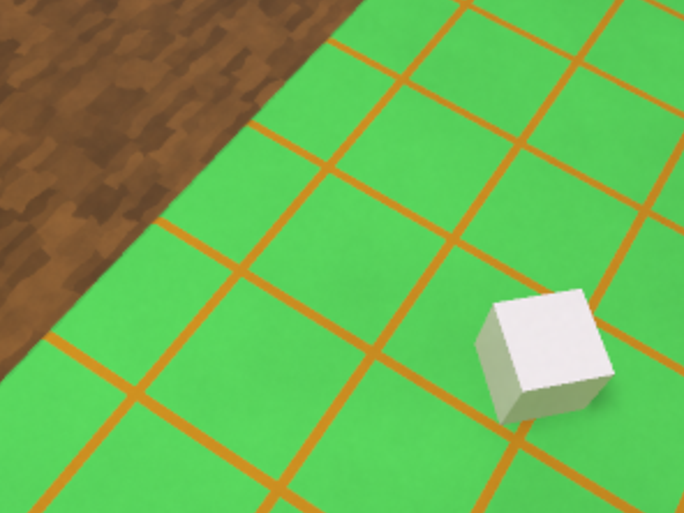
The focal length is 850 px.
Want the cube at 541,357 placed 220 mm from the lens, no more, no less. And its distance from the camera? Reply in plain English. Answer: The depth is 246 mm.
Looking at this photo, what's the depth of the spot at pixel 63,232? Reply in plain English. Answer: Estimated at 1188 mm.
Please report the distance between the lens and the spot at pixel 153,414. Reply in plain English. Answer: The spot at pixel 153,414 sits about 260 mm away.
